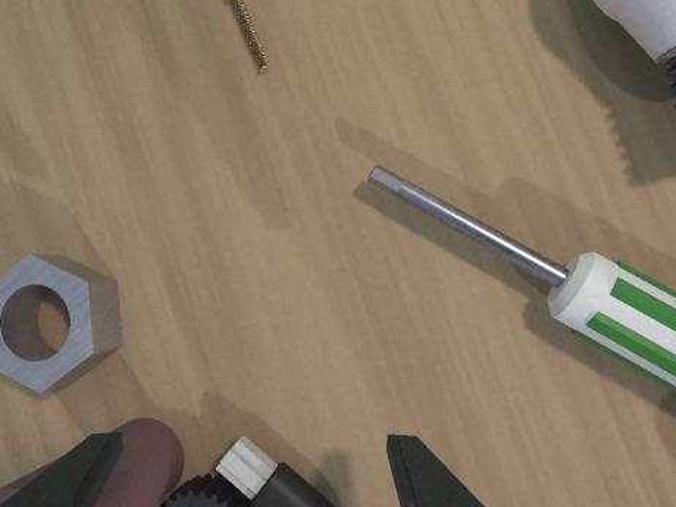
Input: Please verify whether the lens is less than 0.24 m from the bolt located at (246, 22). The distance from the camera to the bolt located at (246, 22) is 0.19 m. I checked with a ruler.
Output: Yes
